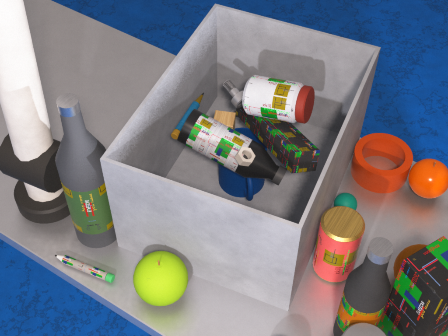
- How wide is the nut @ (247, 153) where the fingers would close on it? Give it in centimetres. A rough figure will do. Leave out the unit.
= 3
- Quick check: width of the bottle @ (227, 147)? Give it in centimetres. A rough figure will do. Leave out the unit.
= 6
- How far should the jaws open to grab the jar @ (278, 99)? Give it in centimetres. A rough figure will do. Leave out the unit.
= 6
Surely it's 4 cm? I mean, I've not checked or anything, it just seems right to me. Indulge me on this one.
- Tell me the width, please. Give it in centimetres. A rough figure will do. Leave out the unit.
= 6
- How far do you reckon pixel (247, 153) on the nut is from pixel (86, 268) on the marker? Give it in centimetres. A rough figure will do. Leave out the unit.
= 32
